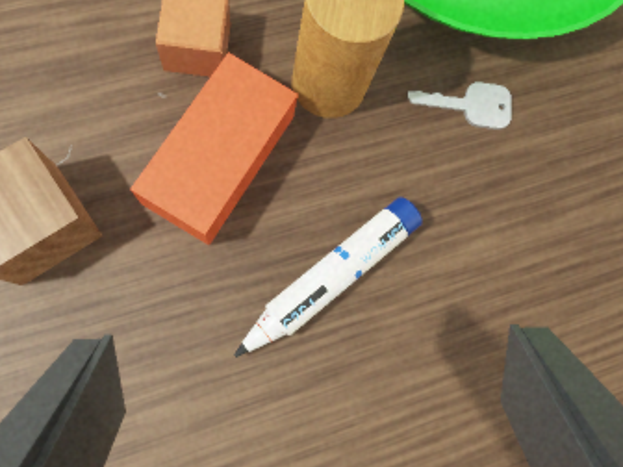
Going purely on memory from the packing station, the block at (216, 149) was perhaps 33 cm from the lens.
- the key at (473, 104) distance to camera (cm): 31.5
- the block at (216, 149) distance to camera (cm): 26.8
